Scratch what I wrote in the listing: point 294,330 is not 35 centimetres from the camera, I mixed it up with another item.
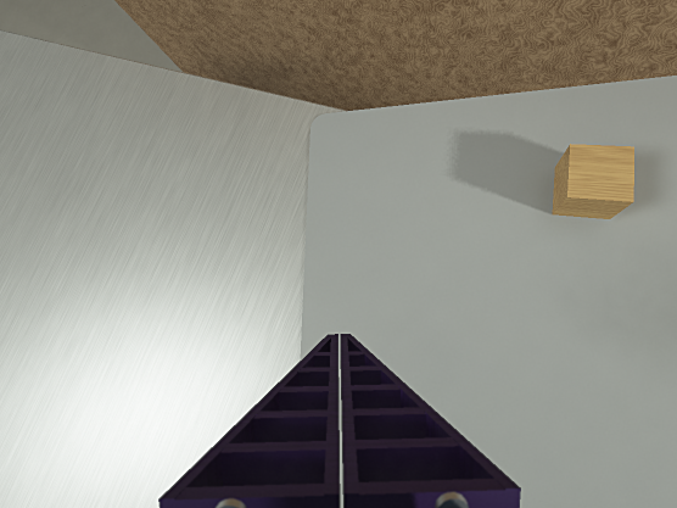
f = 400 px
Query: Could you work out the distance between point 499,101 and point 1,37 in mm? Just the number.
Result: 568
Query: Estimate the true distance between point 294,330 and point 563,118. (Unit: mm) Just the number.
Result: 261
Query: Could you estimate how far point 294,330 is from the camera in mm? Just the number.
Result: 316
